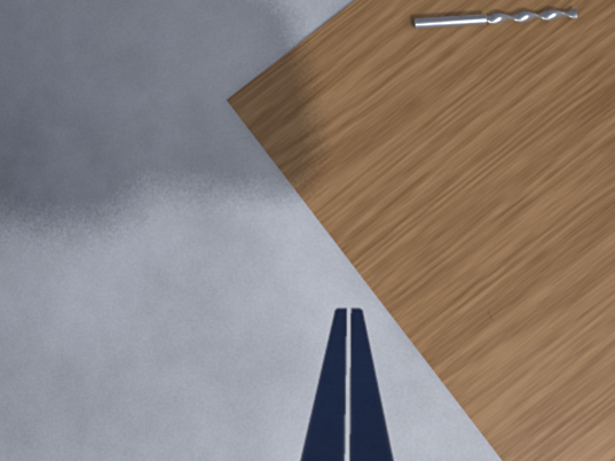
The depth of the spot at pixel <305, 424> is 7.9 inches.
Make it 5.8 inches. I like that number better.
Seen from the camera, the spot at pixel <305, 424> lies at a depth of 7.9 inches.
